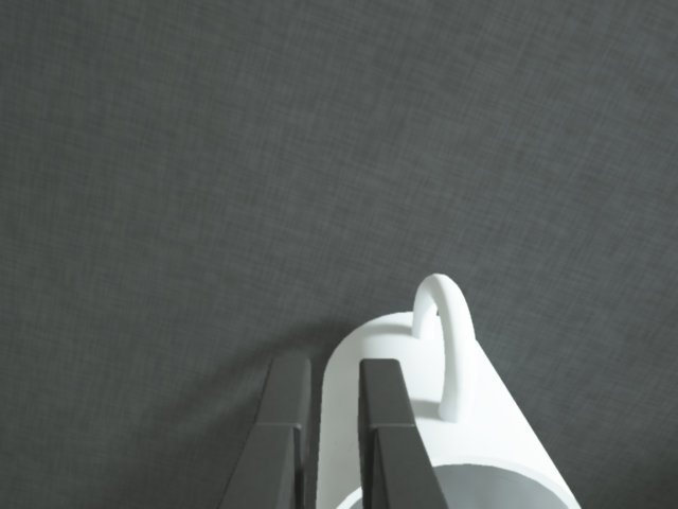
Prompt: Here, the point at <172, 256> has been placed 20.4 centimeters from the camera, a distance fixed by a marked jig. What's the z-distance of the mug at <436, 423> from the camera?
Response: 13.6 centimeters.

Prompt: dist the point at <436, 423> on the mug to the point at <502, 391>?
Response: 4.7 centimeters.

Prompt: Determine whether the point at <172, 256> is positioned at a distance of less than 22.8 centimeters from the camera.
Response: Yes.

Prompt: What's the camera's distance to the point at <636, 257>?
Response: 20.5 centimeters.

